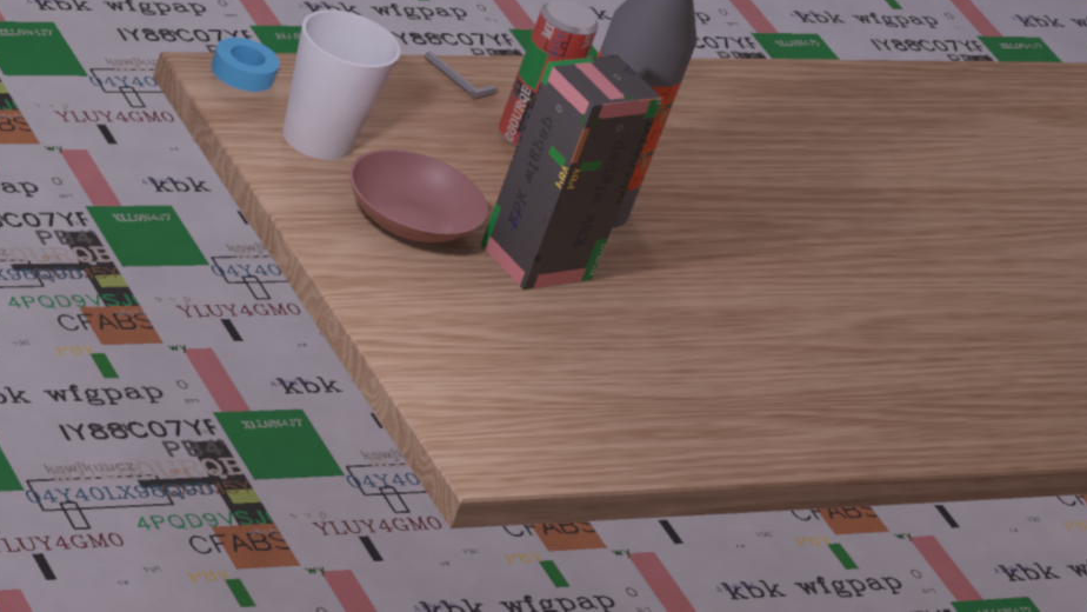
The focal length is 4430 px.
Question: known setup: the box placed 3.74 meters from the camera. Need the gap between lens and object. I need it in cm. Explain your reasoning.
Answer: Distance = 374.0 cm (given)
No estimate is needed, so the answer is 374.0 cm.
